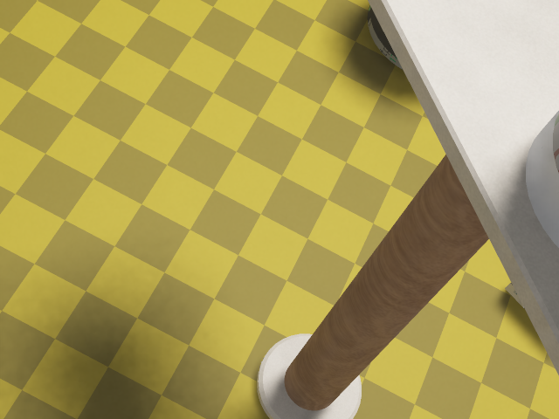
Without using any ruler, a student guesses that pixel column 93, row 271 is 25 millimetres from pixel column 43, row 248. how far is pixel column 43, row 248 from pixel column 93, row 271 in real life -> 30 millimetres
